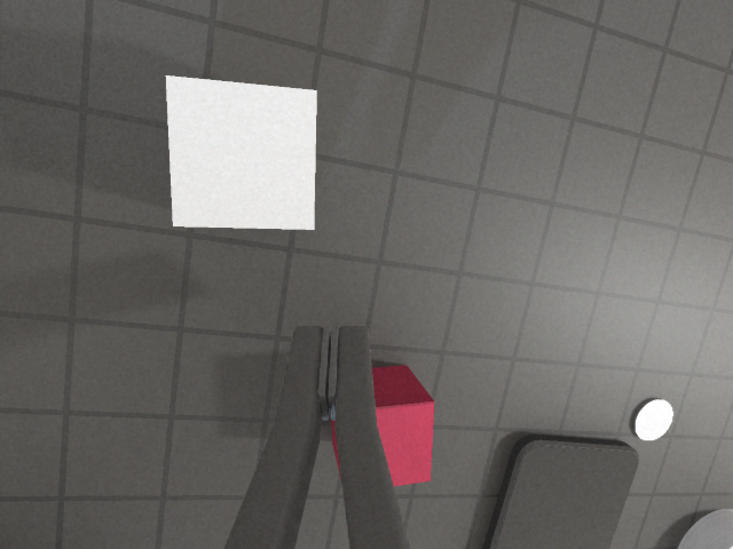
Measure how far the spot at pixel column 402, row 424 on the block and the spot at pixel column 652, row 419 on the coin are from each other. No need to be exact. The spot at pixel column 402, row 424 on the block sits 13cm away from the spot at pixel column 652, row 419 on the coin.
13cm.
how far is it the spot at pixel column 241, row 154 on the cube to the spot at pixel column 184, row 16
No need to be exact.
5cm.
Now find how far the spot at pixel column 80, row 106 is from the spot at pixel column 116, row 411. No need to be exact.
9cm.
